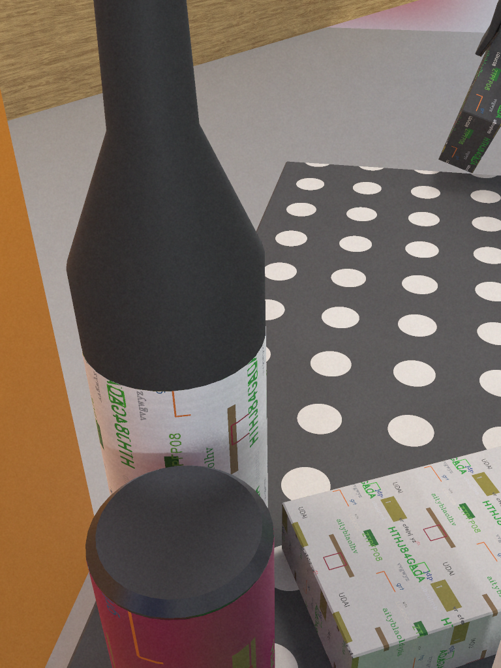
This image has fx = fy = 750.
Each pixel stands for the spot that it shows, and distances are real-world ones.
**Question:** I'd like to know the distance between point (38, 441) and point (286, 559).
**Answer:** 723 millimetres.

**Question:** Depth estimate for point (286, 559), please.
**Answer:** 394 millimetres.

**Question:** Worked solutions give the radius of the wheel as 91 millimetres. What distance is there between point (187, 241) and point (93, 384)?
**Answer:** 79 millimetres.

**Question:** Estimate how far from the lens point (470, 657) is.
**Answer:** 343 millimetres.

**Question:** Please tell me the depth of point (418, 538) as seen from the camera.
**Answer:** 358 millimetres.

